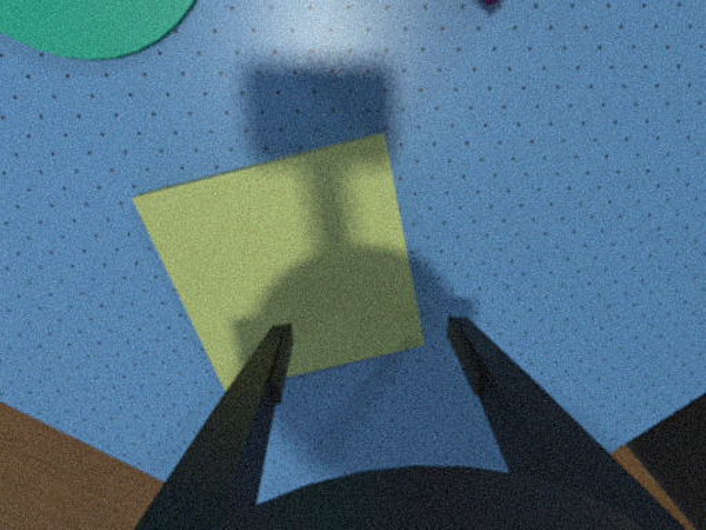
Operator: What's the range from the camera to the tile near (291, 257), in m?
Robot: 0.161
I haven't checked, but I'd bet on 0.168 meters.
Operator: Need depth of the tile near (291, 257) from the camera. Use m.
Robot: 0.161
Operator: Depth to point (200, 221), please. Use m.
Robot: 0.152
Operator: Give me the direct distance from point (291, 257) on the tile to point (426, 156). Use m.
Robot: 0.065
